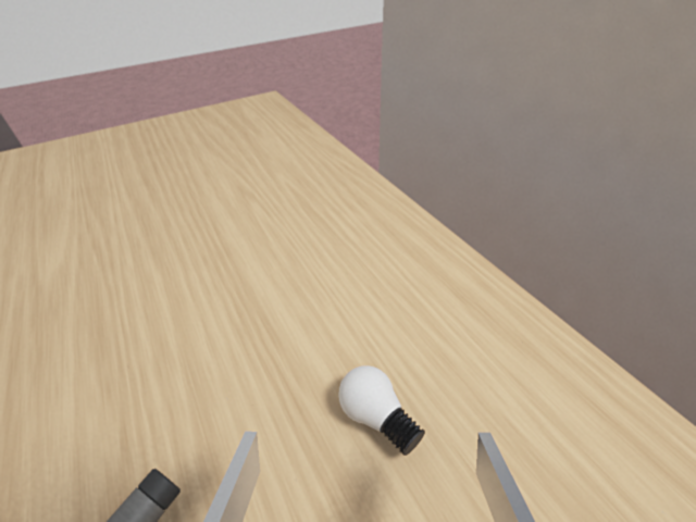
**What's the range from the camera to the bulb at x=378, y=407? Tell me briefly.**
20 centimetres or so.

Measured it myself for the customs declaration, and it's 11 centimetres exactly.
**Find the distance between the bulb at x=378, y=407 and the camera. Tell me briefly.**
11 centimetres from the camera.

